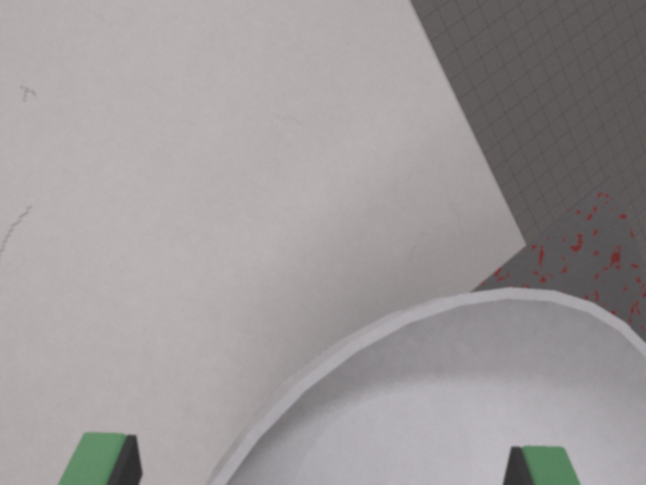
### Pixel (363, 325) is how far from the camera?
205 mm

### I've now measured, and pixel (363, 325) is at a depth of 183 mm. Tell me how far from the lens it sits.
183 mm

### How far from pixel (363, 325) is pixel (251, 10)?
95 mm

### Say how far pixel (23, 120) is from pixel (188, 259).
51 mm

